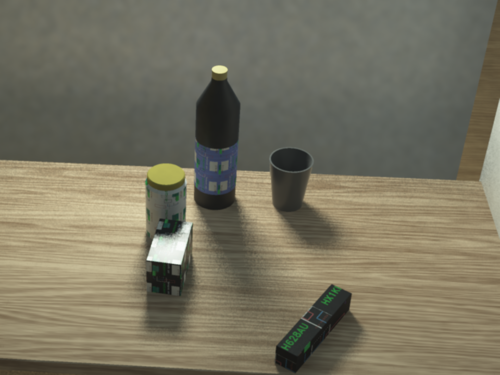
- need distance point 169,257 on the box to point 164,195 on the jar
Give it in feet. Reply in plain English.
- Around 0.4 feet, point to point.
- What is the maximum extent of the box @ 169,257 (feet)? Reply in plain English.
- 0.5 feet or so.
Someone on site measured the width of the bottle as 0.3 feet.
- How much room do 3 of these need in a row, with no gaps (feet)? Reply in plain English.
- Going by the figure you gave, it's 0.9 feet.
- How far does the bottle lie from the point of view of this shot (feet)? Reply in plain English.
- That's 6.6 feet.
